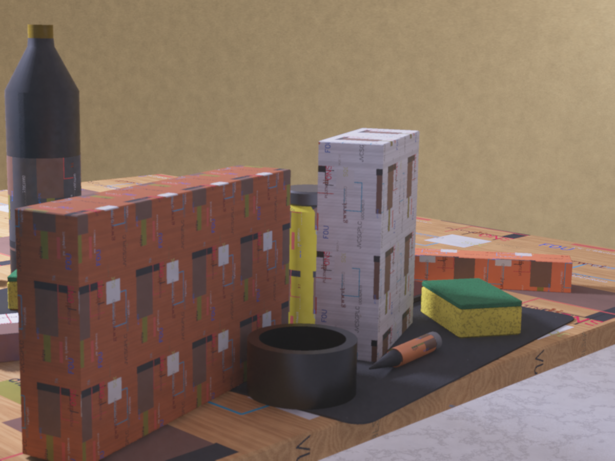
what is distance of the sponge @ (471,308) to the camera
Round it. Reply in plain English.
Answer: Close to 44 in.
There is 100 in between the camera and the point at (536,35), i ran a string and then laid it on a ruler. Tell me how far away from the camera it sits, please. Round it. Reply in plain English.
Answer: Depth: 100 in.
